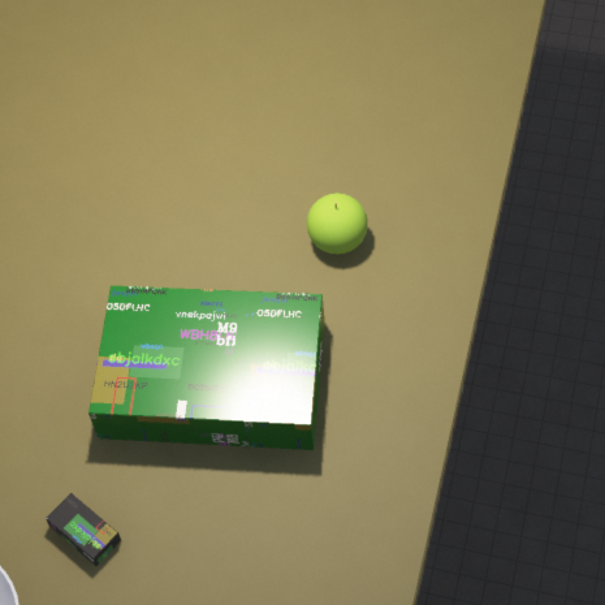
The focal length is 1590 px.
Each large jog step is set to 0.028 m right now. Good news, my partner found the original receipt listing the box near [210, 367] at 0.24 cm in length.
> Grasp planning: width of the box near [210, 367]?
About 0.17 m.
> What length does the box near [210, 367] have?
That 0.24 cm doesn't fit this picture. I'd estimate 0.24 m.
